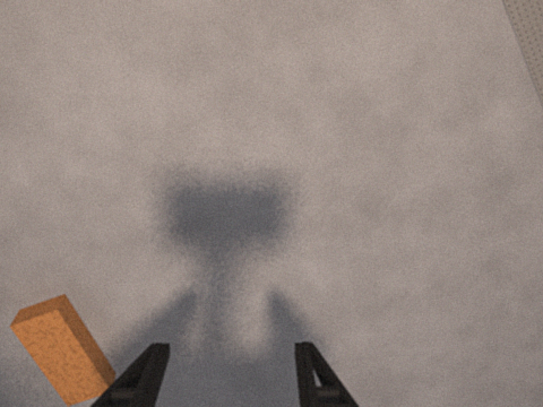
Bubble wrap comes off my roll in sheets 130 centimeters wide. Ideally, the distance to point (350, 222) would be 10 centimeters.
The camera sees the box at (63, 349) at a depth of 36.3 centimeters.
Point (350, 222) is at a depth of 36.4 centimeters.
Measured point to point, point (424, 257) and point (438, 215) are 3.5 centimeters apart.
